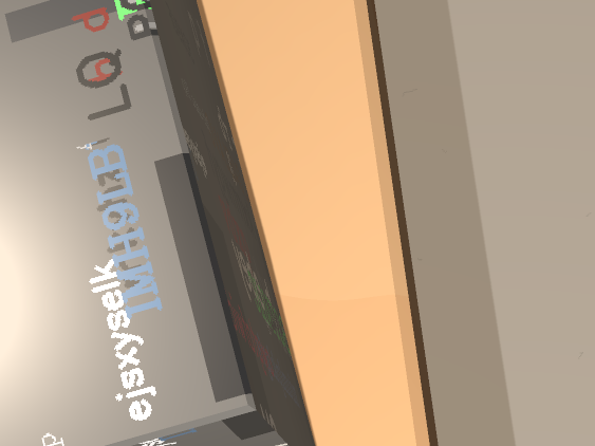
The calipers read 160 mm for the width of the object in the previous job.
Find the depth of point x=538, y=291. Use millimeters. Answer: Point x=538, y=291 sits 1307 millimeters from the camera.
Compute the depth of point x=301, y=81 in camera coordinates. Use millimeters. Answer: Point x=301, y=81 has a depth from the camera of 374 millimeters.
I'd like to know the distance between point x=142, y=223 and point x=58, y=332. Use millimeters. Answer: The vector from point x=142, y=223 to point x=58, y=332 has a length of 18 millimeters.
